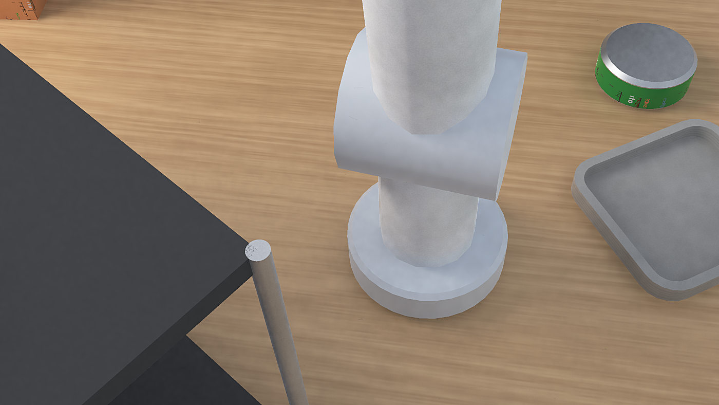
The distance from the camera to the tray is 65 cm.
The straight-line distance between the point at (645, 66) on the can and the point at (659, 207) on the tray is 14 cm.
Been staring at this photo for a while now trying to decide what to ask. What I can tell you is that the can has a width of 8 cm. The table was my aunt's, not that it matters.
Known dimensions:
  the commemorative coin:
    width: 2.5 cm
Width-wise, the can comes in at 8 cm.
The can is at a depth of 68 cm.
